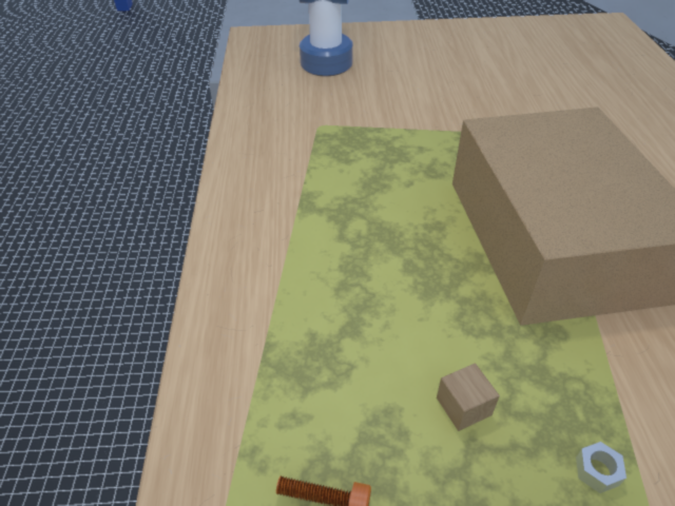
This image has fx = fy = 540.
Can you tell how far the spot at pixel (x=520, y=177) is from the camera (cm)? Looks like 46.1 centimetres.
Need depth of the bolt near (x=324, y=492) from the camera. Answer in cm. Maybe 34.3 centimetres.
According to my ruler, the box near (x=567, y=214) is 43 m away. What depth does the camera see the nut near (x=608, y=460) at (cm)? Roughly 36.4 centimetres.
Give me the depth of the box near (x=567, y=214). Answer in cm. That 43 m doesn't fit this picture. I'd estimate 42.8 centimetres.
